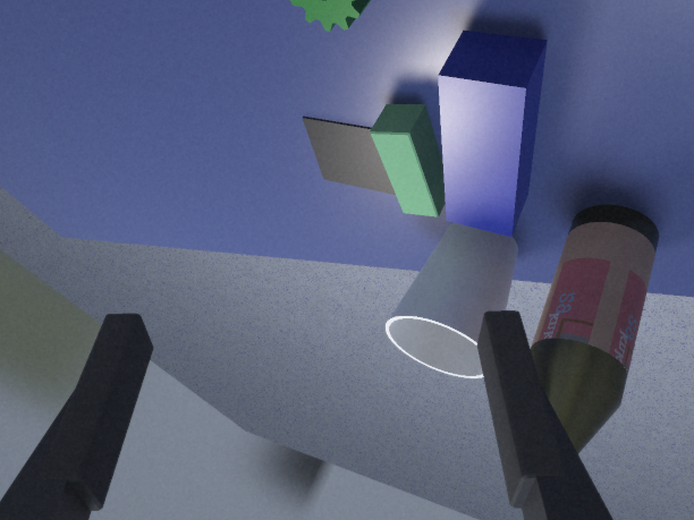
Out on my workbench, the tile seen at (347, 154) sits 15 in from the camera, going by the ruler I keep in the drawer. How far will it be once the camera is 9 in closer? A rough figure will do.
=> 6 in
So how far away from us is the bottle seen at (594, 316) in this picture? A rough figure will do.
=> 11 in
